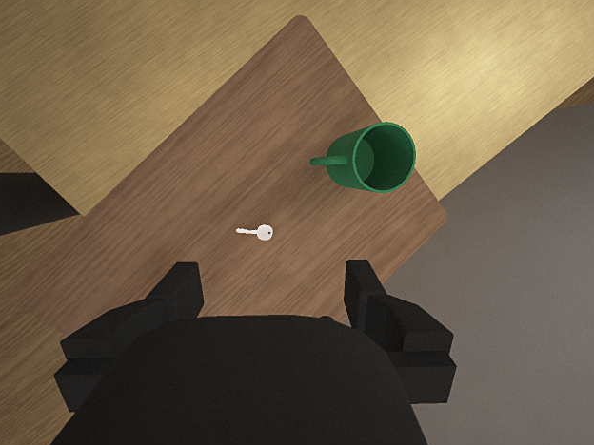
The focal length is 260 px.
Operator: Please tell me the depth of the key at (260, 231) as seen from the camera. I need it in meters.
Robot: roughly 0.384 m
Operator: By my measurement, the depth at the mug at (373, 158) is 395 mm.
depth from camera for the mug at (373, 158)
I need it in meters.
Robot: 0.395 m
